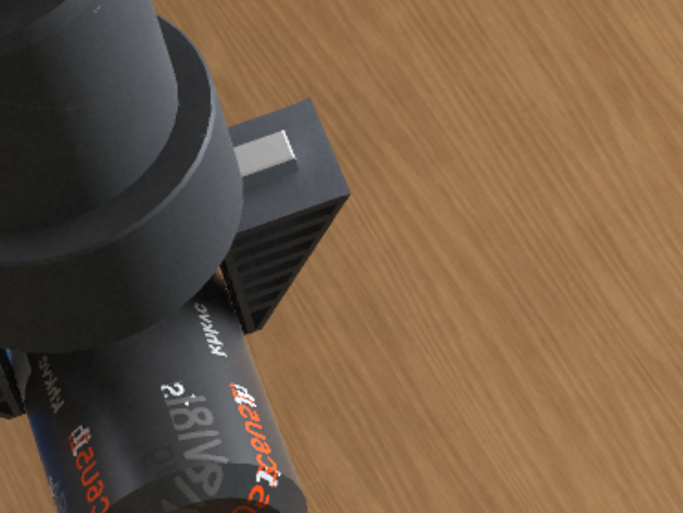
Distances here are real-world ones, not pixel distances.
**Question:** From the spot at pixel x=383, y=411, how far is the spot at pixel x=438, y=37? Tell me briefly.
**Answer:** About 292 mm, straight-line.

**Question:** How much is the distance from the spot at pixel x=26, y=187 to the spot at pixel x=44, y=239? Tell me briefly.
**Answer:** approx 17 mm

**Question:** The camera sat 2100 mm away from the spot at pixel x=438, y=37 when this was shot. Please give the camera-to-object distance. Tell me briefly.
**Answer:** That's 2100 mm.

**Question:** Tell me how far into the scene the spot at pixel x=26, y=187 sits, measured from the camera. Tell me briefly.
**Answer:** That's 693 mm.

